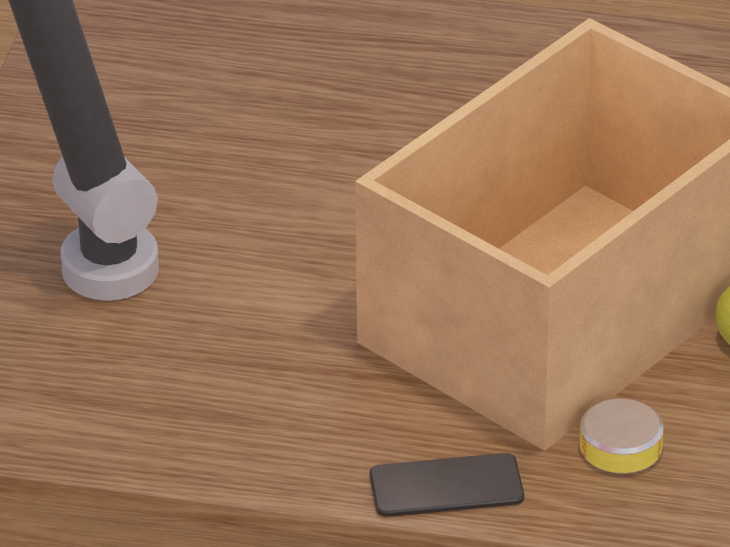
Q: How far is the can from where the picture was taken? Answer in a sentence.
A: The can has a depth from the camera of 12.7ft.
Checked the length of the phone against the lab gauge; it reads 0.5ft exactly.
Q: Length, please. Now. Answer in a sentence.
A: Along its longest axis, the phone measures 0.5ft.
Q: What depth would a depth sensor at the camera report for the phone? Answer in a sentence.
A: Seen from the camera, the phone lies at a depth of 12.8ft.
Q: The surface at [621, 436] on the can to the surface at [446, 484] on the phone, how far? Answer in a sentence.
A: Measured in 3D, the distance from the surface at [621, 436] on the can to the surface at [446, 484] on the phone is 0.6ft.
